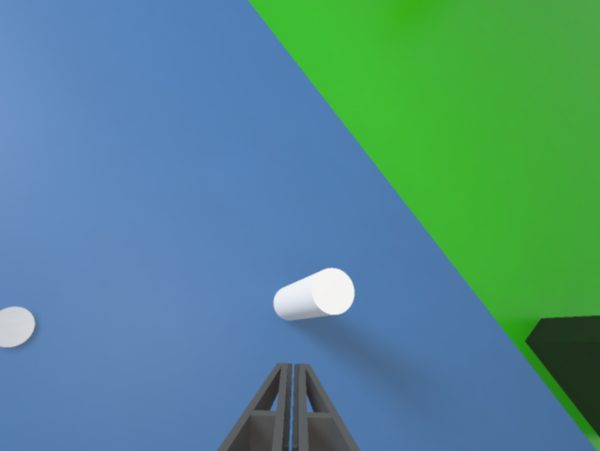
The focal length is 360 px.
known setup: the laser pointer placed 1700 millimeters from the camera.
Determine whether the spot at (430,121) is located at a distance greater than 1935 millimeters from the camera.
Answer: No
